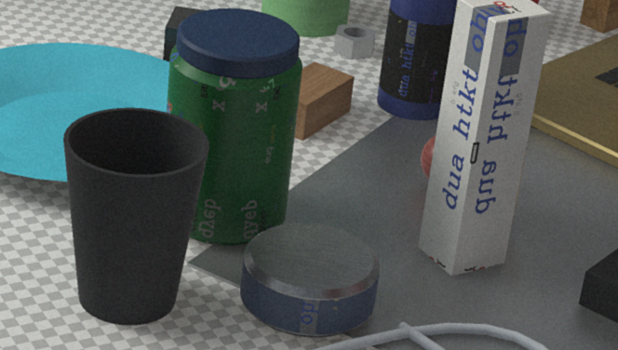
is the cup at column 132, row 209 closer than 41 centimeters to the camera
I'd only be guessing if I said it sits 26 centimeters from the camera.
No

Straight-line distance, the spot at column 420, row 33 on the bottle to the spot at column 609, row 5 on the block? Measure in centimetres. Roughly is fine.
About 29 centimeters

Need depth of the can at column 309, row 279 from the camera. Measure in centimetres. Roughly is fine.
About 98 centimeters

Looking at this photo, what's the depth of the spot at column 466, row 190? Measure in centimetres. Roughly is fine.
About 103 centimeters

